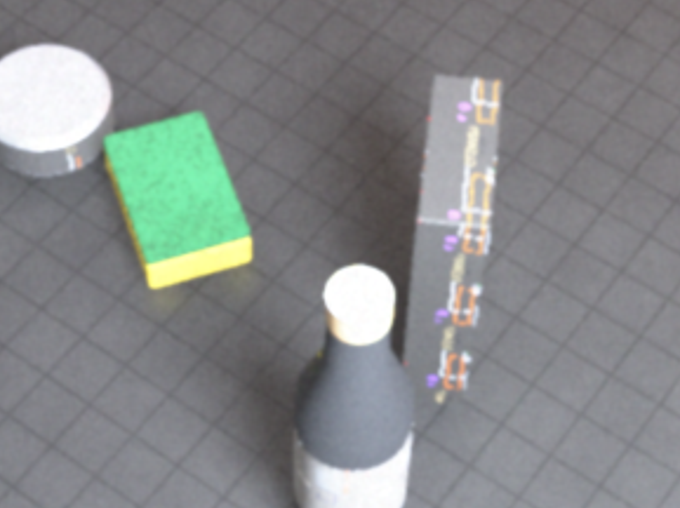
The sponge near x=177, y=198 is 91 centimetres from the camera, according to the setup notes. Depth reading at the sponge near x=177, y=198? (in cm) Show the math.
Distance from the camera = 91.0 cm (your figure)
There's nothing to calculate: the depth is 91.0 cm.
